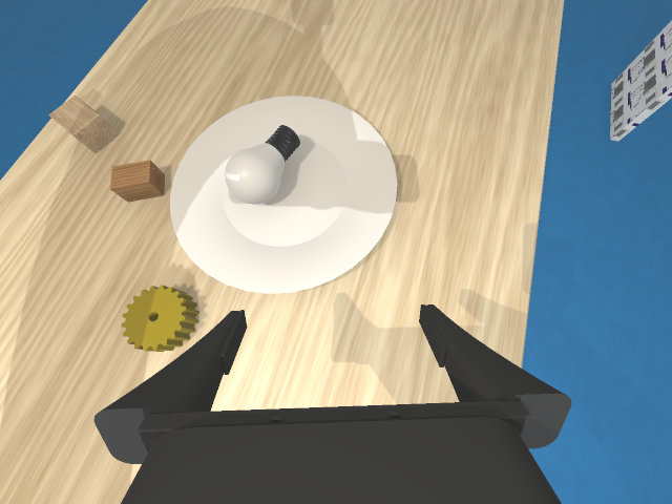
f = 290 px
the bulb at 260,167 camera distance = 0.25m
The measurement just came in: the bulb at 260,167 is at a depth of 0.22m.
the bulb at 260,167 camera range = 0.22m
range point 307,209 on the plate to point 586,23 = 2.09m
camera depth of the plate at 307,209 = 0.25m
